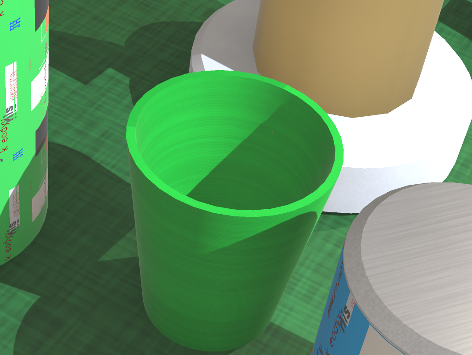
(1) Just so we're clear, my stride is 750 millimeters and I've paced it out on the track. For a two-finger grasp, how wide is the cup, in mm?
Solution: 68
